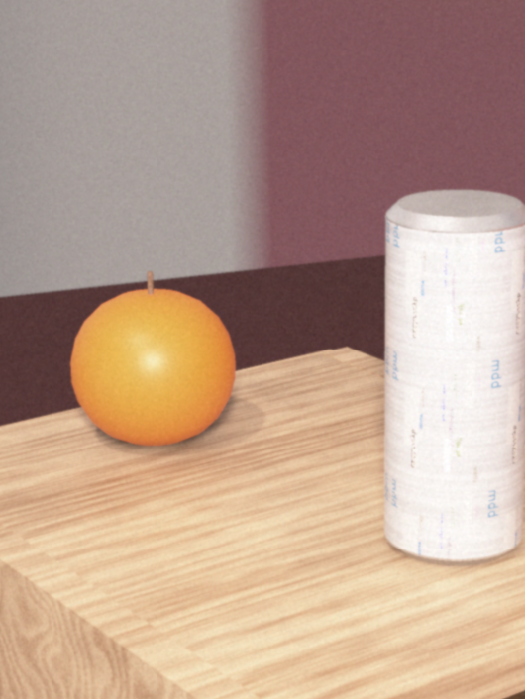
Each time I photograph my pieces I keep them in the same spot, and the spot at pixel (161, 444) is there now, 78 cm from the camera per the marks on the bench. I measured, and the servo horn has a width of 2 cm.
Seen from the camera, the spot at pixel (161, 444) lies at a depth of 78 cm.
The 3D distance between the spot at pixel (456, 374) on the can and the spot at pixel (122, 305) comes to 19 cm.
